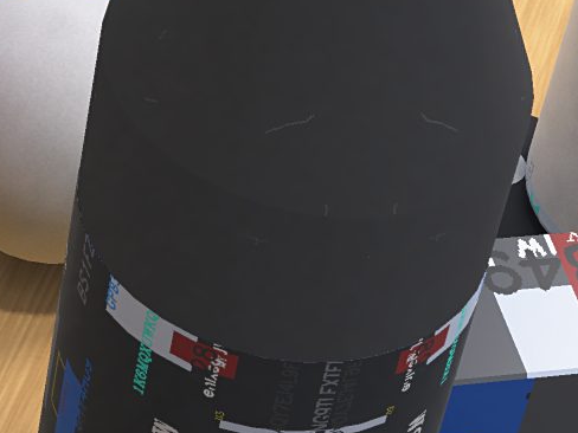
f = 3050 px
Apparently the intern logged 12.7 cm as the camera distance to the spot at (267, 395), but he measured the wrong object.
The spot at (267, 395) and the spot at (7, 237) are 19.3 cm apart.
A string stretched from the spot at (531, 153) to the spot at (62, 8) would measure 13.9 cm.
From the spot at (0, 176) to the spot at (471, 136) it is 21.6 cm.
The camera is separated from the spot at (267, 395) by 53.1 cm.
